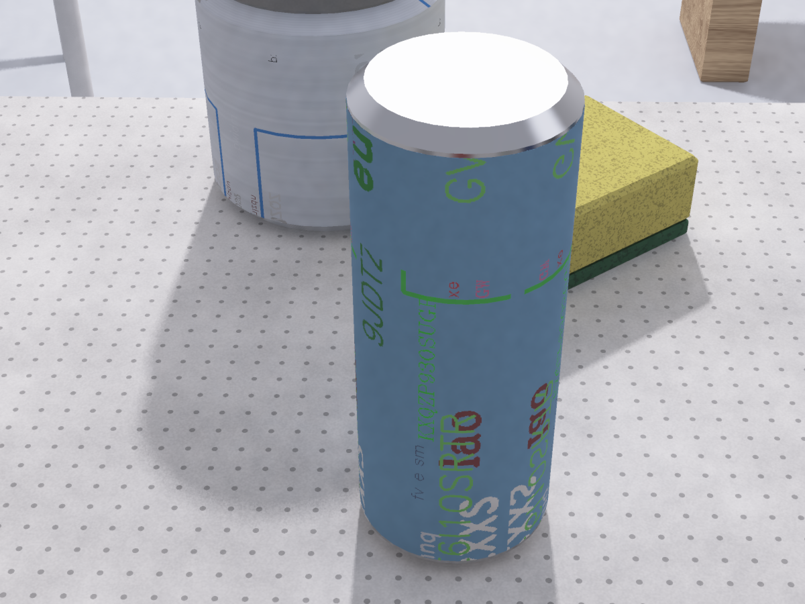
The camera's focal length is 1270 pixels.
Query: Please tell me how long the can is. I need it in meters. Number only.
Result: 0.138
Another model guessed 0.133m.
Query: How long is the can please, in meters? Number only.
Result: 0.138
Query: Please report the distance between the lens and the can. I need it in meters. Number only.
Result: 0.283
